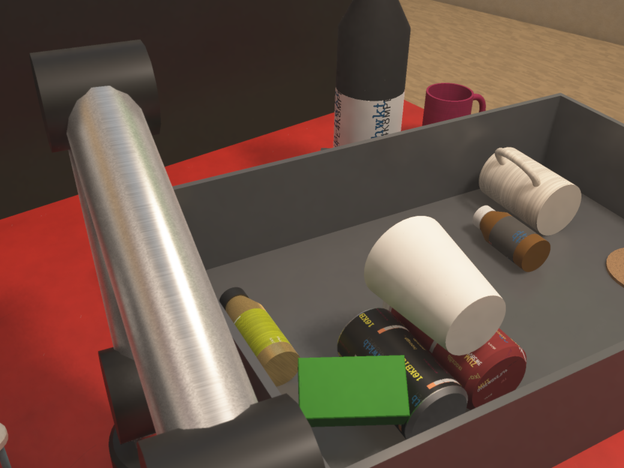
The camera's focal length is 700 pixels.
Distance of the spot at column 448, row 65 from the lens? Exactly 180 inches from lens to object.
The depth is 180 inches.
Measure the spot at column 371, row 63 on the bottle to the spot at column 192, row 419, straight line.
28.9 inches
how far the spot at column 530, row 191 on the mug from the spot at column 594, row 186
I get 7.3 inches.
